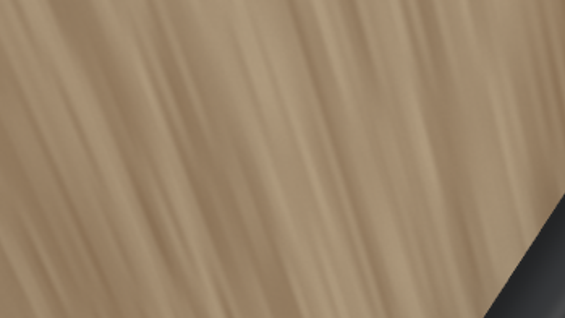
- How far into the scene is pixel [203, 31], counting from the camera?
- Approx. 5.1in.
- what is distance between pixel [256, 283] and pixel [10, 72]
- Approx. 2.2in.
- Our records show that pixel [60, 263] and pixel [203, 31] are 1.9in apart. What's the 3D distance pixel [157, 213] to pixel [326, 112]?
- Approx. 1.3in.
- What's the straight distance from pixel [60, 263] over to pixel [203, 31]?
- 1.9in.
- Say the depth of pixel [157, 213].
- Approx. 5.4in.
